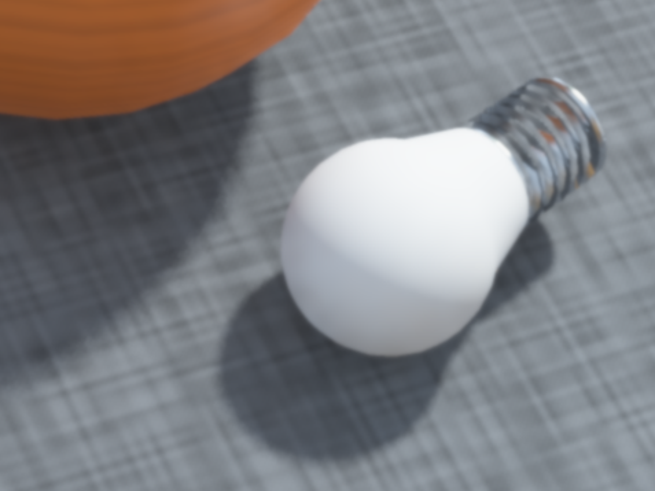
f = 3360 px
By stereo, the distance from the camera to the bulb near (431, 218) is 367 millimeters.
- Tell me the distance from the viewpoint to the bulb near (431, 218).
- 367 millimeters.
